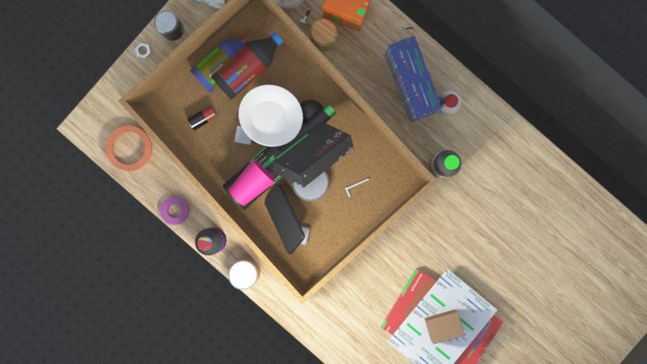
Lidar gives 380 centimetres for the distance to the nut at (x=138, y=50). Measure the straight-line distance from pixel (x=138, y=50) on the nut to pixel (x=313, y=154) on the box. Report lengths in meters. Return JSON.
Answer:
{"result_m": 0.63}
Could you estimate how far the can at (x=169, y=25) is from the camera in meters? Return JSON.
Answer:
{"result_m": 3.65}
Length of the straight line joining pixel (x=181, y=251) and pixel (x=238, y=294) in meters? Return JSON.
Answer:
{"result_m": 0.26}
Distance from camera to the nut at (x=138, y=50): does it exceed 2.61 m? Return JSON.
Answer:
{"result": true}
